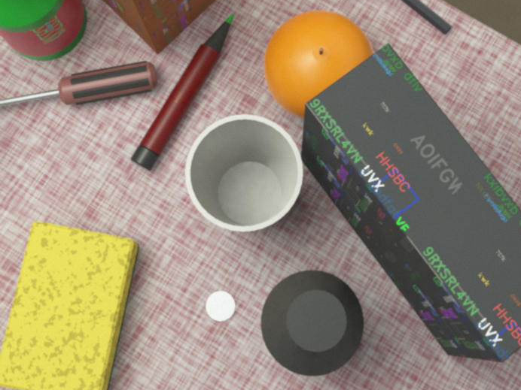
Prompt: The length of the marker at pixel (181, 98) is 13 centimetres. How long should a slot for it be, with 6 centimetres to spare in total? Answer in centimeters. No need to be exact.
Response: 19 centimetres

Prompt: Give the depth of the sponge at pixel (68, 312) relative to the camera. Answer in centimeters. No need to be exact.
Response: 72 centimetres

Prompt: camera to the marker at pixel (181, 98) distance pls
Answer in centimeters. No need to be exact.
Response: 78 centimetres

